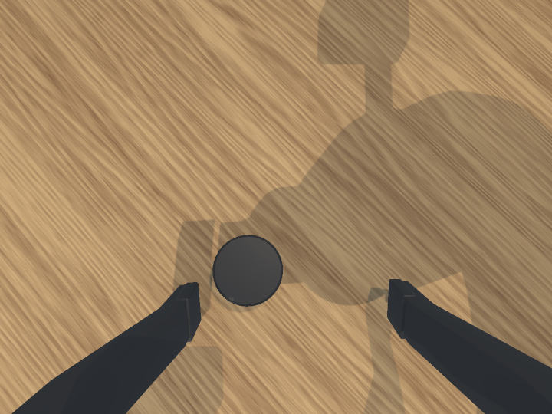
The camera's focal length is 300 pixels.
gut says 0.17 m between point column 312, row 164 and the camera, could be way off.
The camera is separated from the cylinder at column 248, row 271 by 0.16 m.
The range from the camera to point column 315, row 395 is 0.17 m.
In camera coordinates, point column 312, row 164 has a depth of 0.19 m.
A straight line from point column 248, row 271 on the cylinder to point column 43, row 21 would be 0.22 m long.
